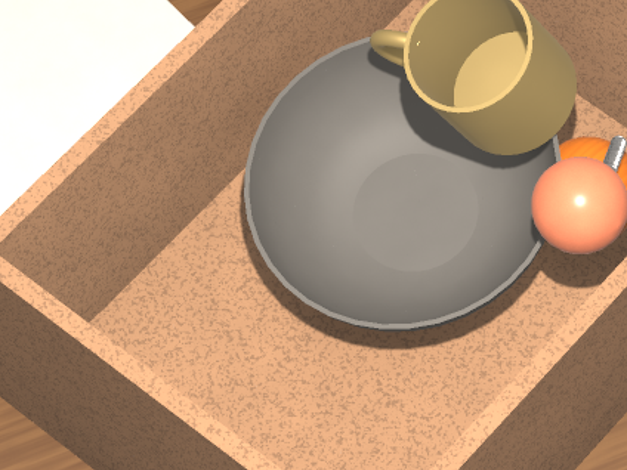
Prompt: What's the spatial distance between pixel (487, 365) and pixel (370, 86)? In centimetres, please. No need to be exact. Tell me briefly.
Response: That's roughly 19 cm.

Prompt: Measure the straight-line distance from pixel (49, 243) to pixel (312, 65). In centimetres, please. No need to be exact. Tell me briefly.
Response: The distance is about 21 cm.

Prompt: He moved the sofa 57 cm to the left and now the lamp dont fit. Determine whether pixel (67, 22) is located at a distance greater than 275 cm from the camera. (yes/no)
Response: No

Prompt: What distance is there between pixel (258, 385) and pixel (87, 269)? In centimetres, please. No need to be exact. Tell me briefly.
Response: 12 cm or so.

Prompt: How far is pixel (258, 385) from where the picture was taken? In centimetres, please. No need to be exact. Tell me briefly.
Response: 211 cm.

